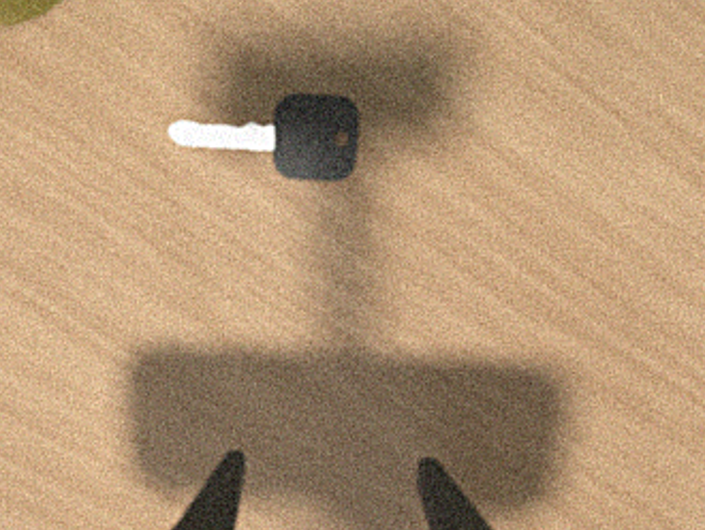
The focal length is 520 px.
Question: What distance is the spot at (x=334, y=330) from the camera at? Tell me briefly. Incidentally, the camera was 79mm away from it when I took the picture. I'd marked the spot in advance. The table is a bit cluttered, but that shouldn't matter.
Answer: The depth of the spot at (x=334, y=330) is 79mm.

